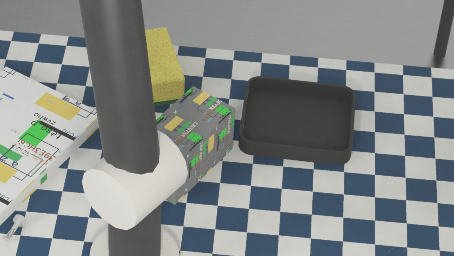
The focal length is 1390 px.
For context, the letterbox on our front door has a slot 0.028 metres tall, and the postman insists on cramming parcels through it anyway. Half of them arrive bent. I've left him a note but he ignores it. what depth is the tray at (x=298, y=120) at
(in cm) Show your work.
True size ≈ 13.8 cm
Edge pixels: (241, 114), (353, 126)
Size in pixels = sqrt((353 - 241)^2 + (126 - 114)^2) = 113 px
Depth = focal length * true size / size in pixels = 1390 * 13.8 / 113 = 169.8 cm
